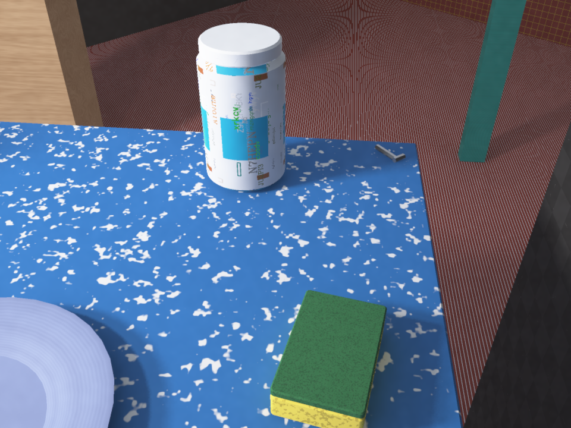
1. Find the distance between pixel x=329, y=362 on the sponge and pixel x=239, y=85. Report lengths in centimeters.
25.9 cm.
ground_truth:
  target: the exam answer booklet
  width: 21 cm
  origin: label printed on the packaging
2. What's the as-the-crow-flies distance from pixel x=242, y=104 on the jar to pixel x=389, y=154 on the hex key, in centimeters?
19.8 cm.
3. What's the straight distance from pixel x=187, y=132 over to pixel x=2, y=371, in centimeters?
36 cm.
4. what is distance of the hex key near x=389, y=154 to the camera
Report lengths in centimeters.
63.6 cm.
